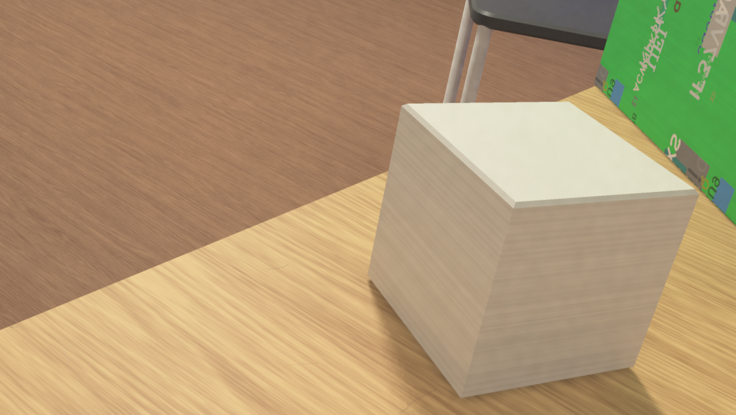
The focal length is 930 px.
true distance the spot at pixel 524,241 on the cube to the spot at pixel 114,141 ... 192.2cm
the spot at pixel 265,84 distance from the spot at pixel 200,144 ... 44cm
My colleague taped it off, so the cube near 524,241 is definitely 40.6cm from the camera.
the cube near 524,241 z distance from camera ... 40.6cm
